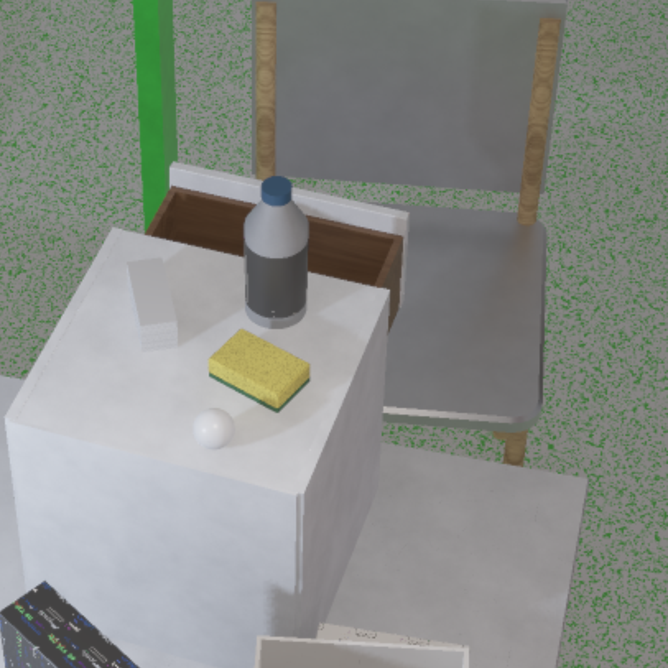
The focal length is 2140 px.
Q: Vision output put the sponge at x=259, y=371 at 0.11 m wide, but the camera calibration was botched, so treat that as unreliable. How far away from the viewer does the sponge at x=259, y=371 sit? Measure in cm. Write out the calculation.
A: Physical span: about 5.8 cm
Endpoints: (245, 396), (272, 345)
Span in the image = sqrt((272 - 245)^2 + (396 - 345)^2) = 58 px
Distance = focal length * physical span / span in the image = 2140 * 5.8 / 58 = 214.0 cm
